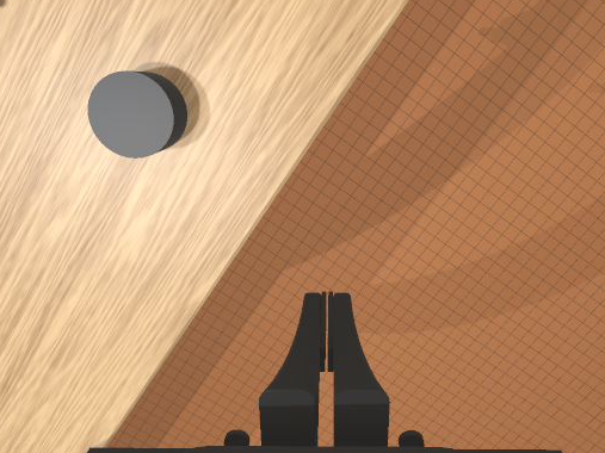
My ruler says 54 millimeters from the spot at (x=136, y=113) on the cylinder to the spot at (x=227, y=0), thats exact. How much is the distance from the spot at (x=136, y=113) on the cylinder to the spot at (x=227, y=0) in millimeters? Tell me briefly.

Straight line: 54 millimeters.

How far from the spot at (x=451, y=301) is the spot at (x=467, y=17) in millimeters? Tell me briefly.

Straight line: 518 millimeters.

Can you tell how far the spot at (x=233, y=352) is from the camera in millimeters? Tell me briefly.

It's 992 millimeters away.

